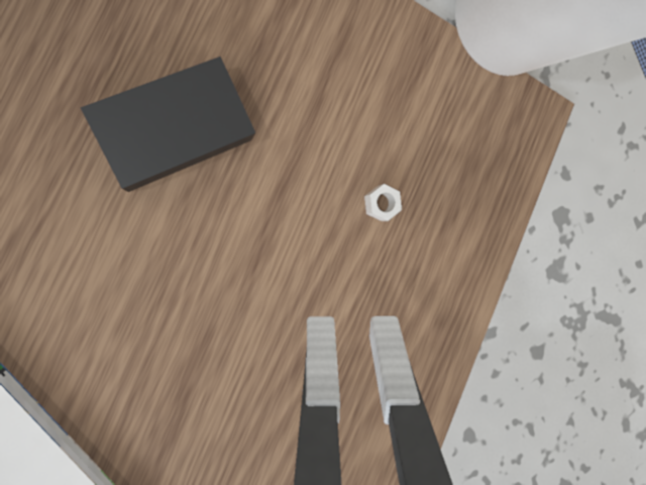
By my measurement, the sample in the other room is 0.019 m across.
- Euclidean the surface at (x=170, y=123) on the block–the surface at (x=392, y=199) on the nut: 0.09 m
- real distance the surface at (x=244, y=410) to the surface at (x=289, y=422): 0.02 m
